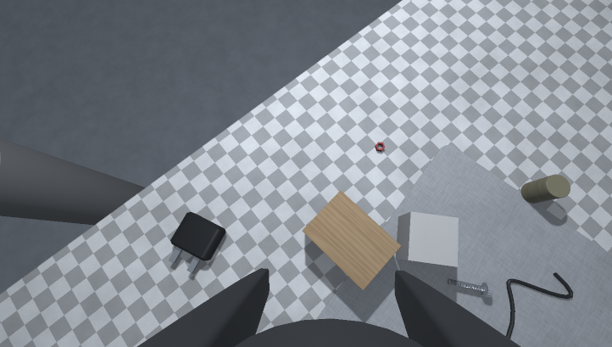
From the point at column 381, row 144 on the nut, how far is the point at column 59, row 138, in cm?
Approximately 129.9 centimetres.
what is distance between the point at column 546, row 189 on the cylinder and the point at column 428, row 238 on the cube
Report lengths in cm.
The distance is about 13.3 centimetres.
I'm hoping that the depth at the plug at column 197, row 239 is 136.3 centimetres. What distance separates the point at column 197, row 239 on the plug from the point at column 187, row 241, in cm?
About 0.9 centimetres apart.
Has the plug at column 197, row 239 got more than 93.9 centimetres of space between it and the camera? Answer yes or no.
no
